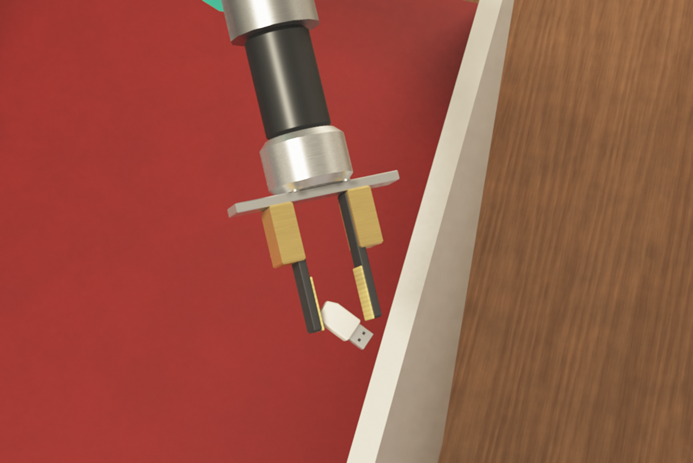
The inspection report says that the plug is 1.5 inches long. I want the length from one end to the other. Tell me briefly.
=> The span of the plug along its longest direction is 1.5 inches.
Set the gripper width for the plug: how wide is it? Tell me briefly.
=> The span of the plug from edge to edge is 0.7 inches.
